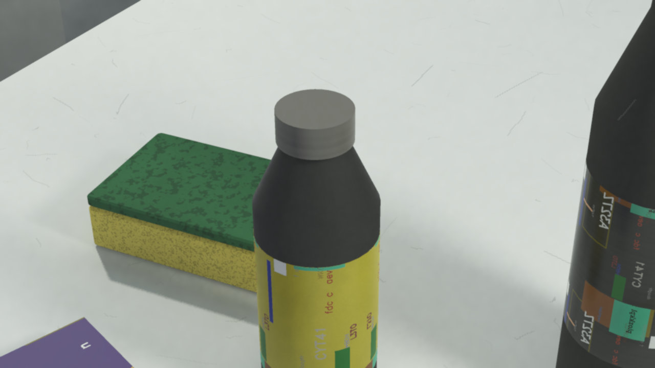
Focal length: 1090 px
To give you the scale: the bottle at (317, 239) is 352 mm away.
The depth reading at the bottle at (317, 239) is 352 mm.
